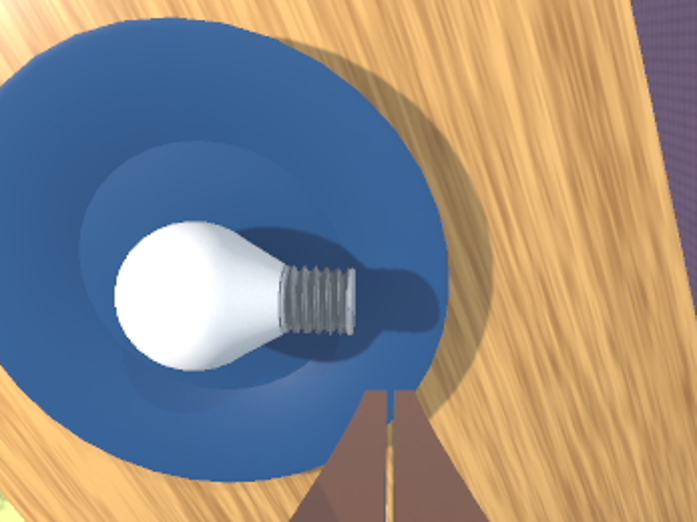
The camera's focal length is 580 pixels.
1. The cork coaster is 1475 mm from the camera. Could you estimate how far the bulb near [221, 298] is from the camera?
The distance between the lens and the bulb near [221, 298] is 196 mm.
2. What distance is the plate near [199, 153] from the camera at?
The camera sees the plate near [199, 153] at a depth of 233 mm.
